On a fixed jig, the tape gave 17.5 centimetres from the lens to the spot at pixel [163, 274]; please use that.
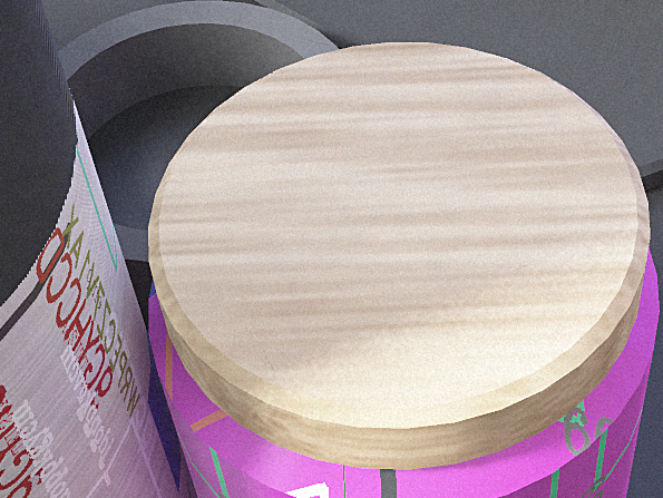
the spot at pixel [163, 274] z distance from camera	17.5 centimetres
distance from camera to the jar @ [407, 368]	16.3 centimetres
